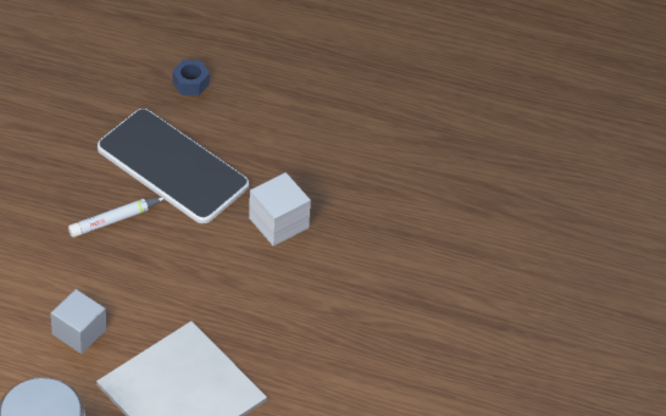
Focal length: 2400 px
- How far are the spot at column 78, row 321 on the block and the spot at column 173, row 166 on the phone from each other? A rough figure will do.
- It comes to 0.2 m.
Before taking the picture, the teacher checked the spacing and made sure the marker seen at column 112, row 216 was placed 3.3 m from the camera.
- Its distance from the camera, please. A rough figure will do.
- No need to estimate: it's 3.3 m.
